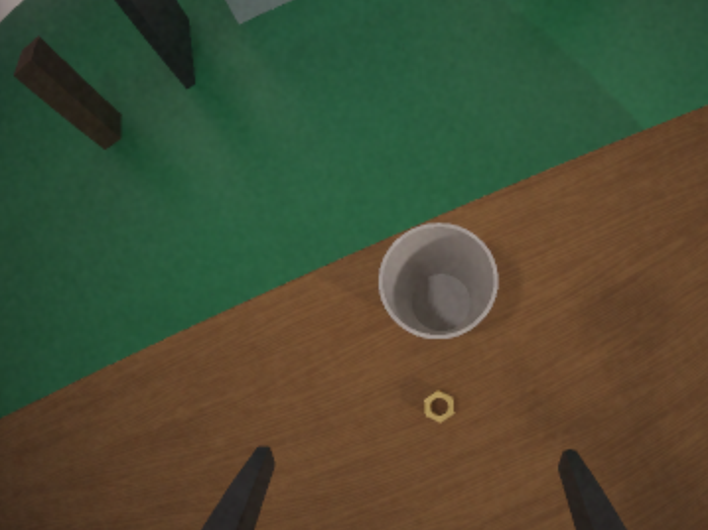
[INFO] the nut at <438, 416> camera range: 346 mm
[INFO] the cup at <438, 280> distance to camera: 389 mm
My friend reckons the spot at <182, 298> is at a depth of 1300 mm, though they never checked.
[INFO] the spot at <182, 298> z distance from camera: 1197 mm
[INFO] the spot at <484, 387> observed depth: 357 mm
